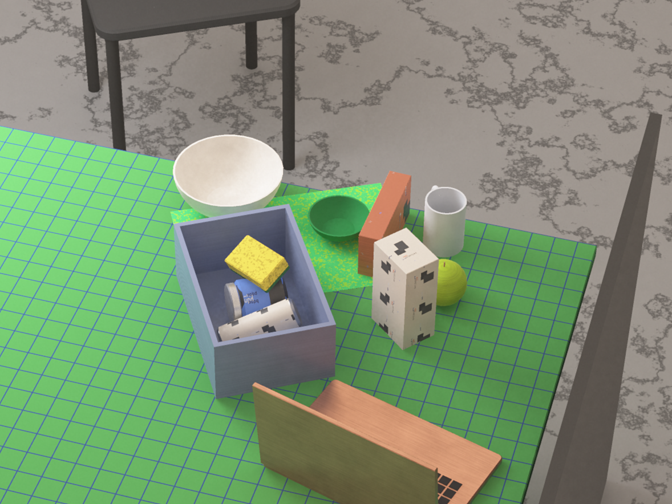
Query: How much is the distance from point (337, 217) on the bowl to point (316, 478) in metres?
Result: 0.64 m
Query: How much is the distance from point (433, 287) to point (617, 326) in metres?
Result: 0.31 m
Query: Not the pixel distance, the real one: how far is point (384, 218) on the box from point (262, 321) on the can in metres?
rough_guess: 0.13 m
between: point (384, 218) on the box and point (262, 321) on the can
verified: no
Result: 0.31 m
